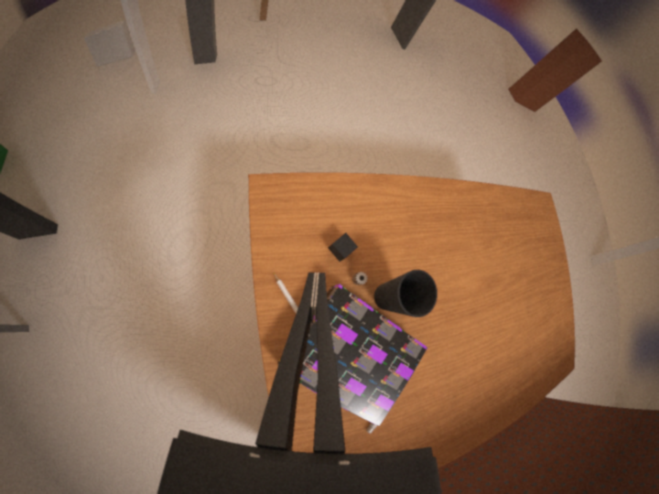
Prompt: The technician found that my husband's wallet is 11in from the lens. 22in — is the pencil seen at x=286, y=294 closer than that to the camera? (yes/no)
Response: yes

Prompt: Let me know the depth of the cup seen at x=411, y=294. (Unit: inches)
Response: 18

